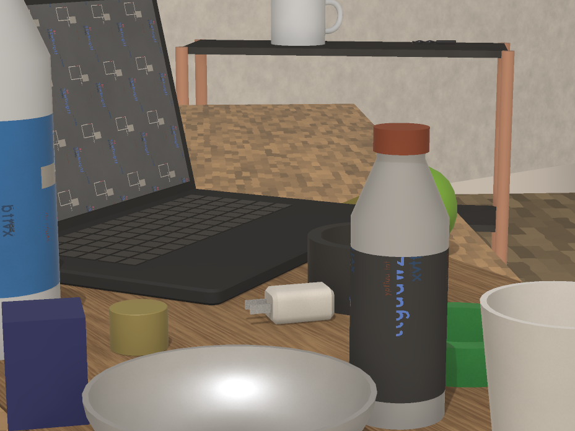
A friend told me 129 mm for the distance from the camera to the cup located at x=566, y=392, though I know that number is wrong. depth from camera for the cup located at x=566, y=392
549 mm
